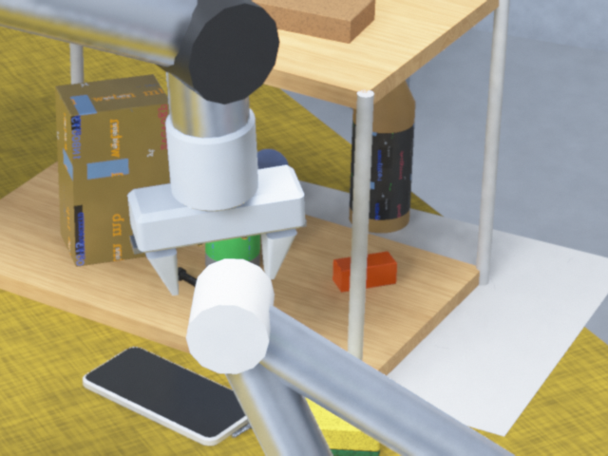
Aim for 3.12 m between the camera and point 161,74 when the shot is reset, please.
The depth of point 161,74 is 2.48 m.
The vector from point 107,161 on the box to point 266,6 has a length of 0.27 m.
